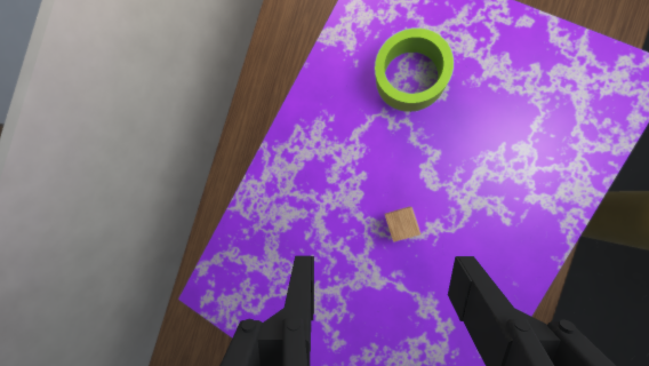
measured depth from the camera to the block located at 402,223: 44.2 centimeters.
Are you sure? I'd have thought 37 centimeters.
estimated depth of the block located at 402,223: 44.2 centimeters.
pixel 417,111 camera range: 48.1 centimeters.
